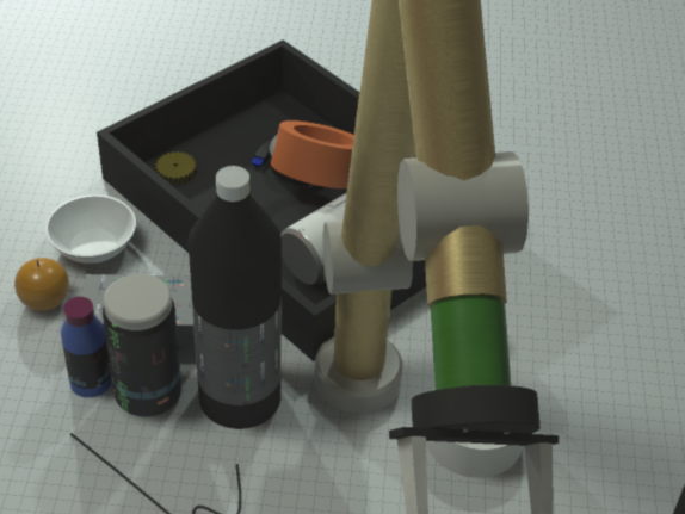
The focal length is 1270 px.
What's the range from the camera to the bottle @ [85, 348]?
Roughly 130 cm
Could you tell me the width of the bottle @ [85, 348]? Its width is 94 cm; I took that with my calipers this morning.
I think there's been a mix-up: it looks like 4 cm, not 94 cm.
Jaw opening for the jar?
Roughly 7 cm
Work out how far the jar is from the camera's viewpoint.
Roughly 125 cm
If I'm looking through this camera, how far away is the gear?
Roughly 160 cm
